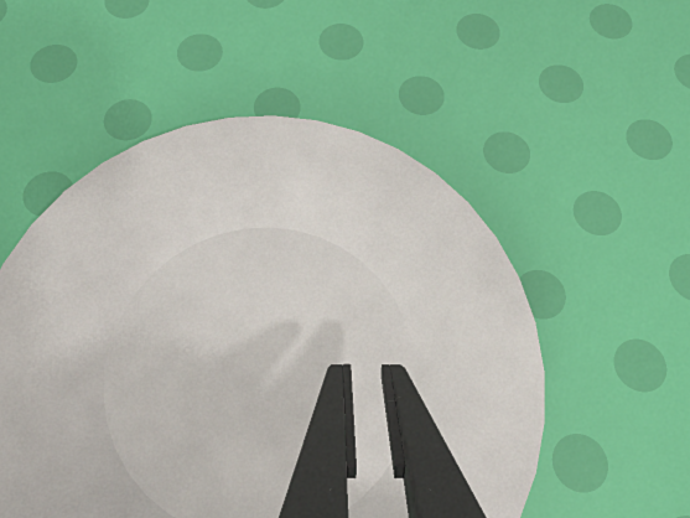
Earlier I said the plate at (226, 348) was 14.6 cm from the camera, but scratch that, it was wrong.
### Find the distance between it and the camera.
20.4 cm

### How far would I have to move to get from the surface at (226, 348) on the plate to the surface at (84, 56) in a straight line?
14 cm

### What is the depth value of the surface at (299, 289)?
21.2 cm

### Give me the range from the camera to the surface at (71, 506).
17.8 cm

